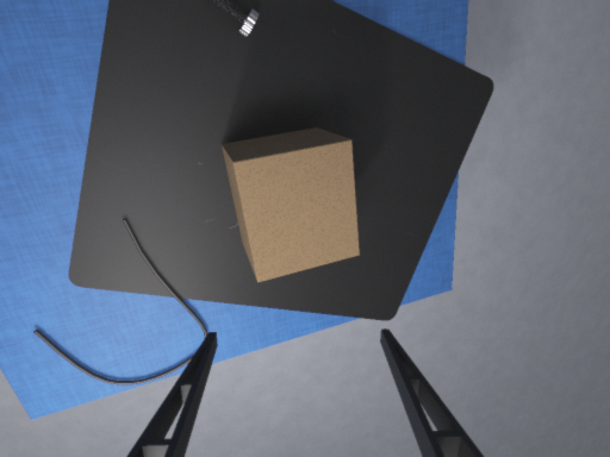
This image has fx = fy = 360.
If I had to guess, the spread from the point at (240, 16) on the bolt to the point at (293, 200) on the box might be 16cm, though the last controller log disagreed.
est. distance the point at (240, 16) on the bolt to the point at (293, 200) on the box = 17.9cm.
